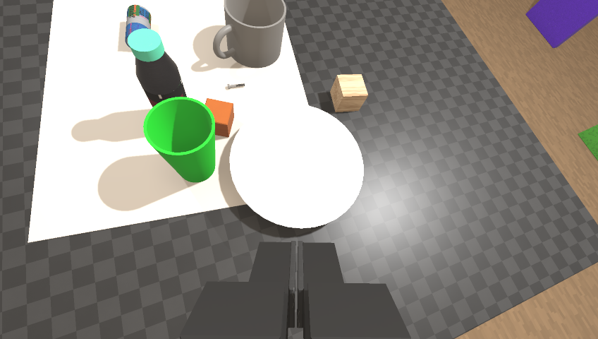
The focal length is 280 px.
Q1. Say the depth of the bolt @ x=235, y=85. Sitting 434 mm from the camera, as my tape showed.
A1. 434 mm

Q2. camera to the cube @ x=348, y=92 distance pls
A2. 423 mm

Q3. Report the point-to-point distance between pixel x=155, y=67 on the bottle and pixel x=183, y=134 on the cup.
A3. 84 mm

